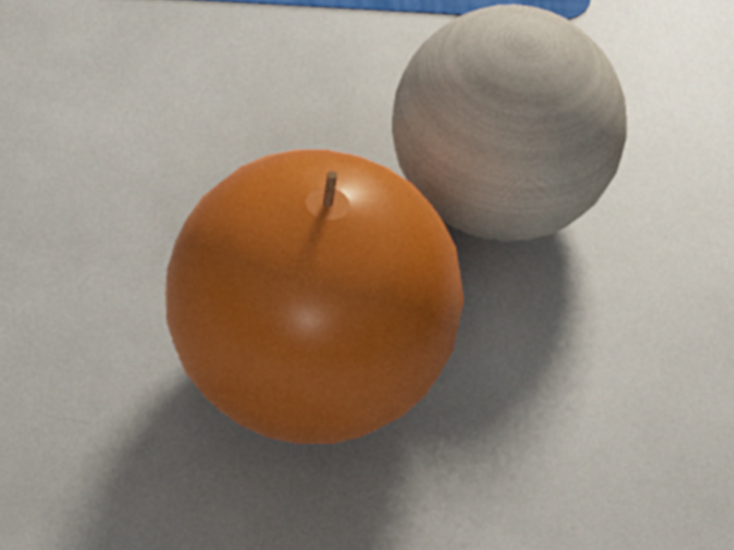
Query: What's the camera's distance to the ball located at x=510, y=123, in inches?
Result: Depth: 27.7 in.
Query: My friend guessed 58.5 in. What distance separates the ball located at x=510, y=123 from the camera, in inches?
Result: Its depth is about 27.7 in.
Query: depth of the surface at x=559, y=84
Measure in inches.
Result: Roughly 27.8 in from the viewpoint.
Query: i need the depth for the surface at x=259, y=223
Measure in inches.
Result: It's about 25.8 in away.
